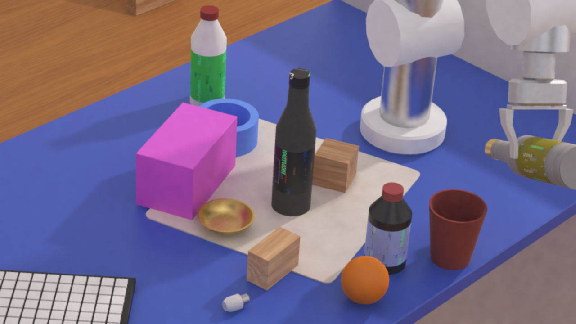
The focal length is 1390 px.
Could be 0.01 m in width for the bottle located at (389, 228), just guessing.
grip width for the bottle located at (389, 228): 0.06 m
